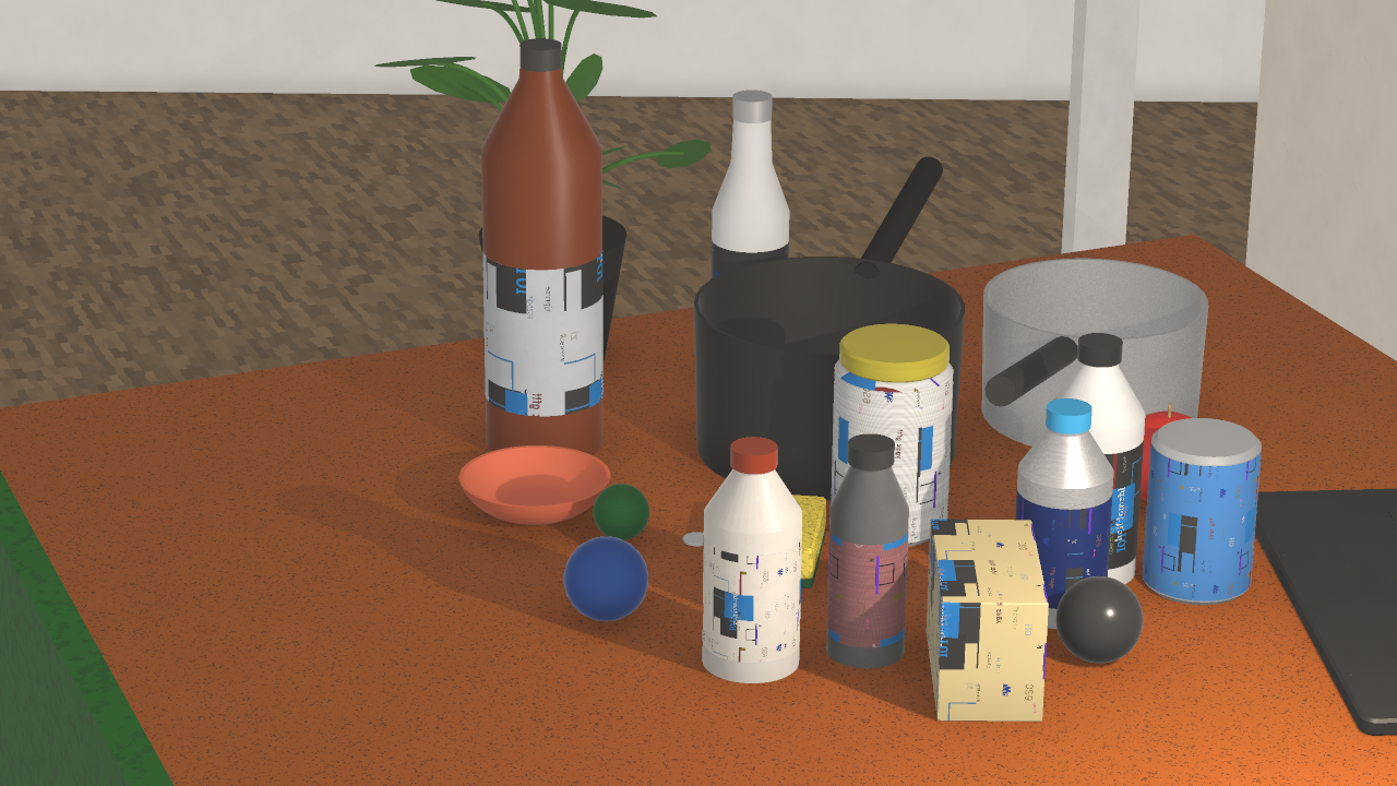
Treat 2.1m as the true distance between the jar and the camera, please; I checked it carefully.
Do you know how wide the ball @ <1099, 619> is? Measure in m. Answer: In reality, the ball @ <1099, 619> is 0.05m wide.
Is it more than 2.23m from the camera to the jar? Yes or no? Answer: No
